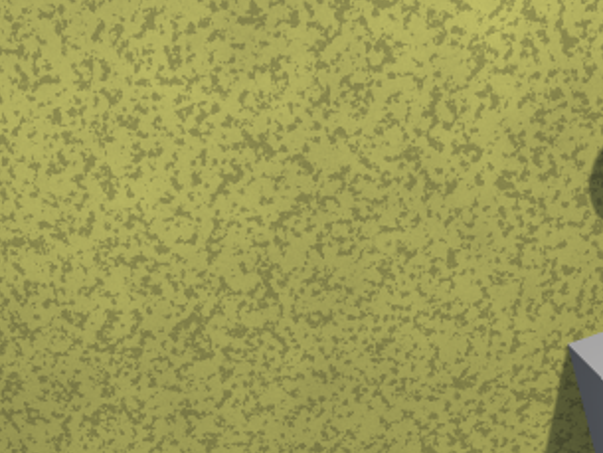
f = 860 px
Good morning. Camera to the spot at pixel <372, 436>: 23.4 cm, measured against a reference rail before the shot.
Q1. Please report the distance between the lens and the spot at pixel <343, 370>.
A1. 22.7 cm.

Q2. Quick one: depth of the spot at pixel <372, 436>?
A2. It's 23.4 cm away.

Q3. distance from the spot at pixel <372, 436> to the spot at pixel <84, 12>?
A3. I get 13.2 cm.

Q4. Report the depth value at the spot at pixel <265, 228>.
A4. It's 21.3 cm away.

